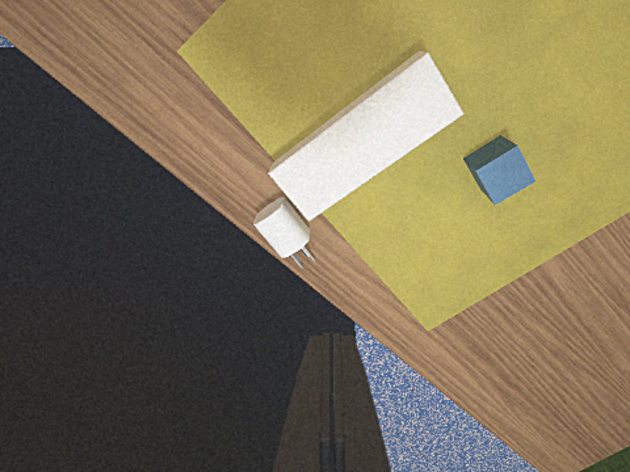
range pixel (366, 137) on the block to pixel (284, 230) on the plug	0.1 meters
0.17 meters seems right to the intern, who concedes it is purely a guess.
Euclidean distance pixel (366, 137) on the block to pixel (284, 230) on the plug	0.1 meters
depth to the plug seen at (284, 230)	0.32 meters
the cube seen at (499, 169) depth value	0.29 meters
